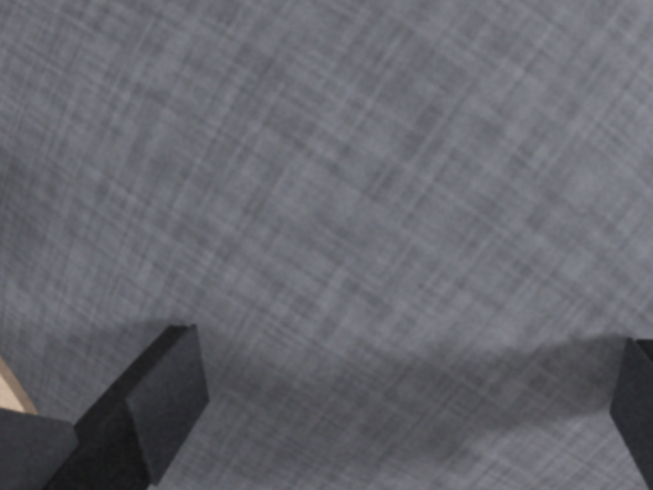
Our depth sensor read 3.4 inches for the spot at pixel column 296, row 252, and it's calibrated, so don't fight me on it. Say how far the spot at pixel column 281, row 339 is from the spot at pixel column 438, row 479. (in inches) 1.7 inches
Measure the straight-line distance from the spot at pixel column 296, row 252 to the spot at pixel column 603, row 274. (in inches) 2.1 inches
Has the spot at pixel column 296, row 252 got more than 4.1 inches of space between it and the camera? no
